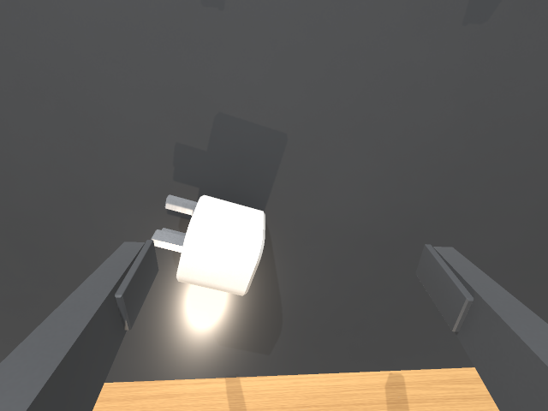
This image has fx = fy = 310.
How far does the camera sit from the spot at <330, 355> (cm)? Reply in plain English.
Somewhere near 24.6 centimetres.
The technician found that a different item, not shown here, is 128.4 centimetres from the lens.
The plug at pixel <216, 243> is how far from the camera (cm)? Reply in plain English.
It's about 14.1 centimetres away.
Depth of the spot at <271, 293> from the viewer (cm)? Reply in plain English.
Close to 21.1 centimetres.
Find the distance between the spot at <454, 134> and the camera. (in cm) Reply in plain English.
About 15.5 centimetres.
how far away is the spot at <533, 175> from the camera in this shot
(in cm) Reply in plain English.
I'd say 16.7 centimetres.
